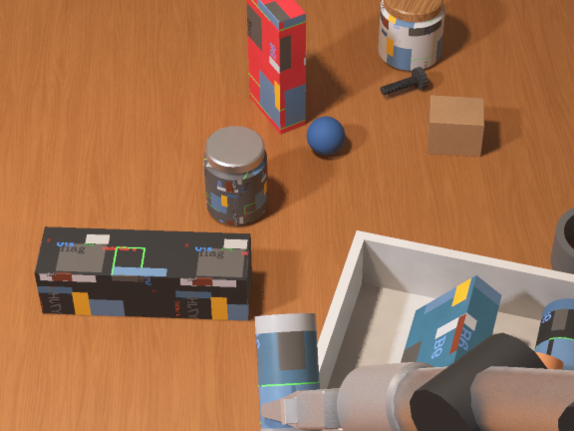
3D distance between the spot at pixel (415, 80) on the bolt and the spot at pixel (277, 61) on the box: 21 cm.
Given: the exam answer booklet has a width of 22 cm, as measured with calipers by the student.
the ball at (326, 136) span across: 4 cm.
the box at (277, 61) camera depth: 171 cm.
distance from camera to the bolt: 183 cm.
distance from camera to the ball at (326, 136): 173 cm.
